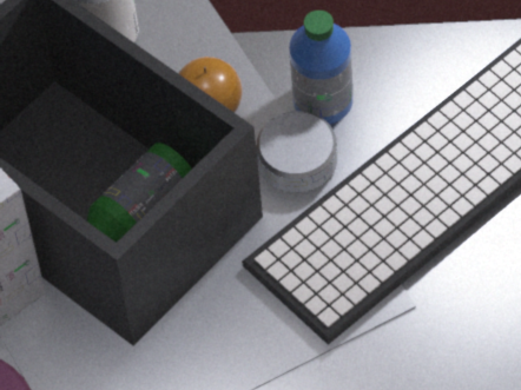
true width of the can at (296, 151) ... 8 centimeters
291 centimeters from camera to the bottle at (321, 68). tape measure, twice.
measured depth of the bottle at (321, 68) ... 291 centimeters
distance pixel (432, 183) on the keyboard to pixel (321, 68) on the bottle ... 17 centimeters
